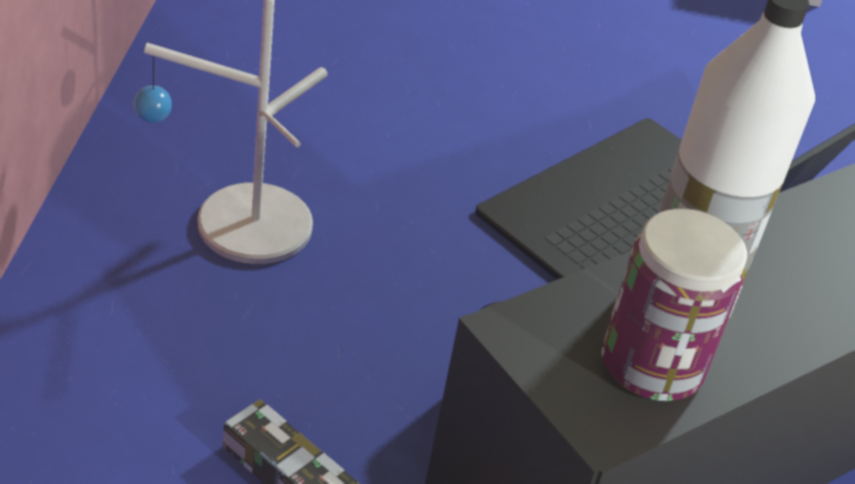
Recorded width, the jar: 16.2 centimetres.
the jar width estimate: 16.2 centimetres
